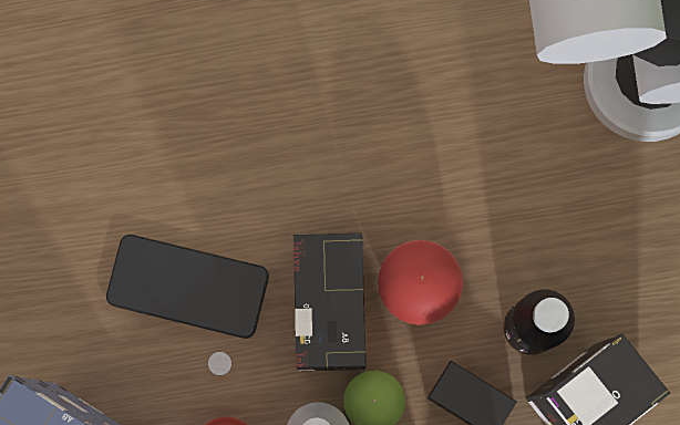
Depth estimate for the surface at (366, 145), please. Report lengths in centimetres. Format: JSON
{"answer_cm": 154.9}
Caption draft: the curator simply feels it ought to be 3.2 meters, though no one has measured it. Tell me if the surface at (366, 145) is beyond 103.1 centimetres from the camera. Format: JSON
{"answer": true}
